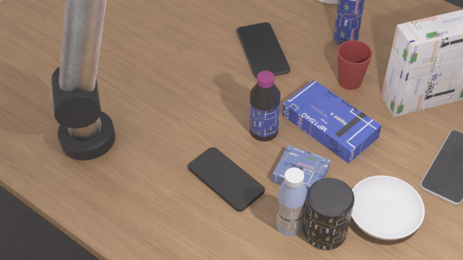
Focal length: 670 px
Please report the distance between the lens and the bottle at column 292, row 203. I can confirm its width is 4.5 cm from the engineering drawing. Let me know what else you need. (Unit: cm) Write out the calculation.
Physical size = 4.5 cm, as given
Edges: (277, 200), (305, 202)
Apparent size = sqrt((305 - 277)**2 + (202 - 200)**2) = 28 px
Distance = focal length * physical size / apparent size = 670 * 4.5 / 28 = 107.7 cm
